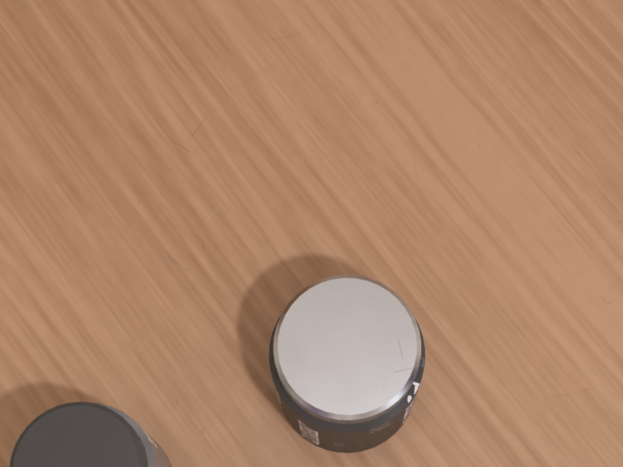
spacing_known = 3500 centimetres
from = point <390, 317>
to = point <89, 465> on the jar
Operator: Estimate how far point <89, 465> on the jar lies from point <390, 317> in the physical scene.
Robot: Roughly 14.3 centimetres. The 3500 centimetres figure must have the wrong number or unit.
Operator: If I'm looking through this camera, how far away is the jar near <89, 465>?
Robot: 58.4 centimetres.
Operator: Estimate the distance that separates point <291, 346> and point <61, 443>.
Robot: 10.7 centimetres.
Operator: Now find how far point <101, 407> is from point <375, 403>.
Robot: 11.8 centimetres.
